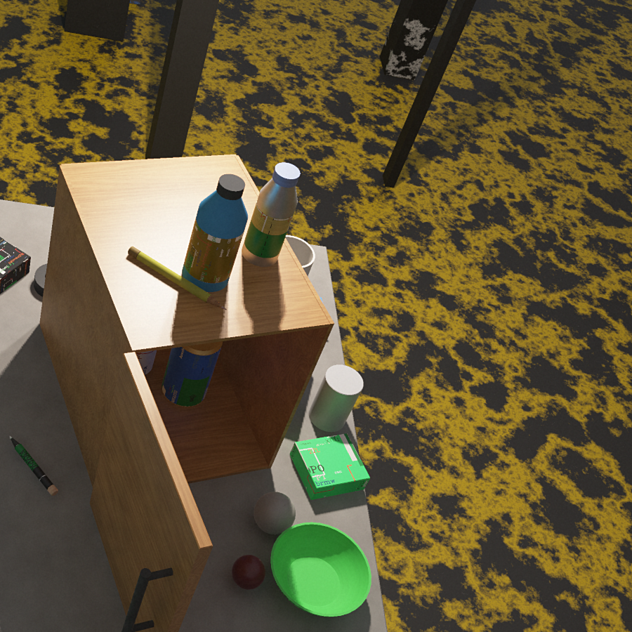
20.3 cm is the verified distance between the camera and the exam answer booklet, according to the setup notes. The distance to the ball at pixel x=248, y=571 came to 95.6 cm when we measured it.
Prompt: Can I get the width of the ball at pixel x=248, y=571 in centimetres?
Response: 3.2 cm wide.

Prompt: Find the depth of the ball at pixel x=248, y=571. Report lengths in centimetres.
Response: You said it's 95.6 cm.

